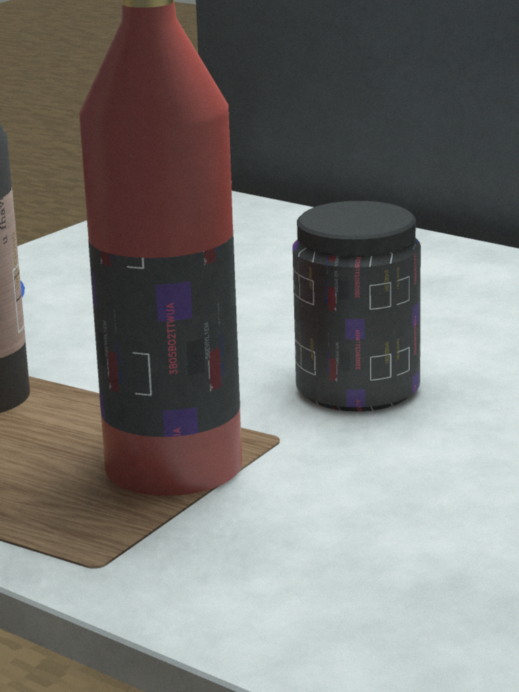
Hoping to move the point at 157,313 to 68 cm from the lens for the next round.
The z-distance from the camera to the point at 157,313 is 100.9 cm.
